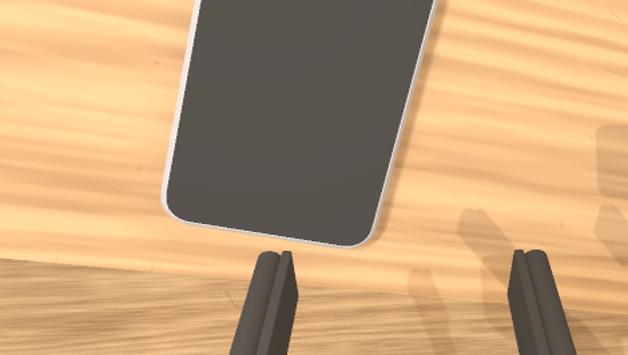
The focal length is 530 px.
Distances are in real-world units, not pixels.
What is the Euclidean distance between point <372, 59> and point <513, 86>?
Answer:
5.4 centimetres
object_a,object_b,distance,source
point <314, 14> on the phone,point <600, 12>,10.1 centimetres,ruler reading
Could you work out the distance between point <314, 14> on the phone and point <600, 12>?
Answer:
10.1 centimetres
